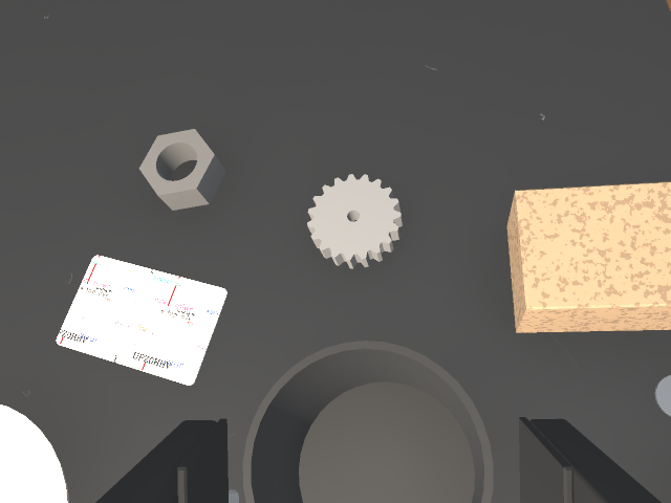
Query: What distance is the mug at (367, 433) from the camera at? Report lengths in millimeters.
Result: around 295 mm
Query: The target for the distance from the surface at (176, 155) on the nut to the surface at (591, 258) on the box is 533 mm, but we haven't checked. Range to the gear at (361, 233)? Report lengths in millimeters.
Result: around 322 mm
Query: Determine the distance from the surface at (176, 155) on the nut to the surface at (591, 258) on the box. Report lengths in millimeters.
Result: around 232 mm
